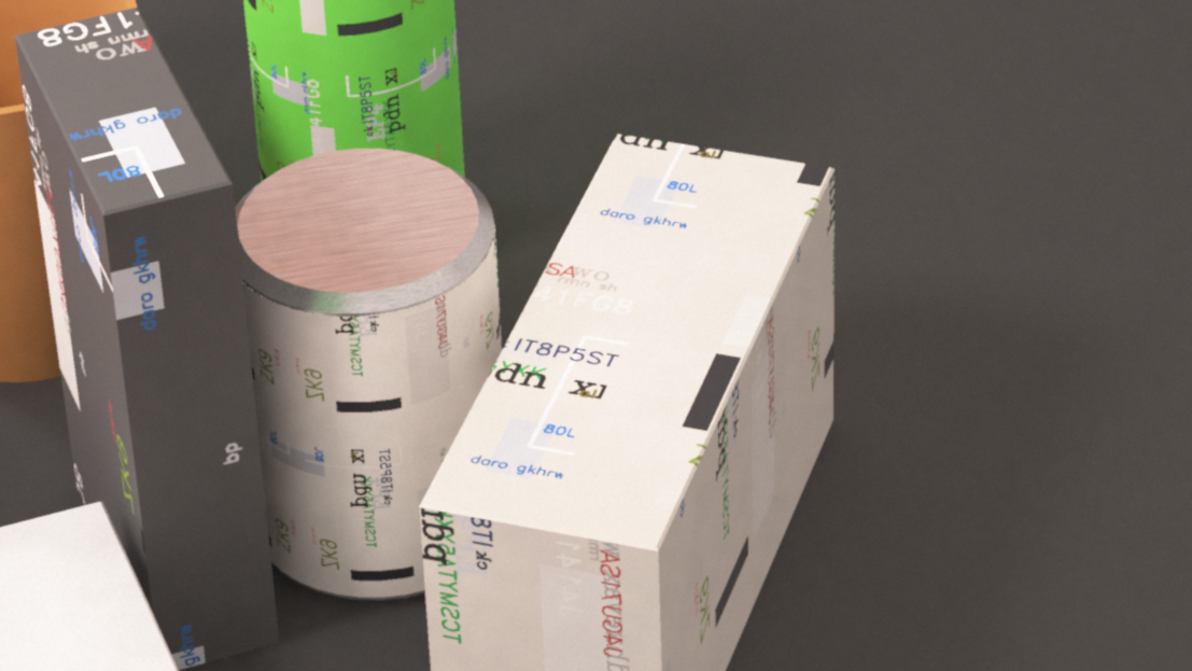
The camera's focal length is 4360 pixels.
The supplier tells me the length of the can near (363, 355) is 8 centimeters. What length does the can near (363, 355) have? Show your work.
True span ≈ 8.0 cm (as stated)
Answer: 8.0 cm
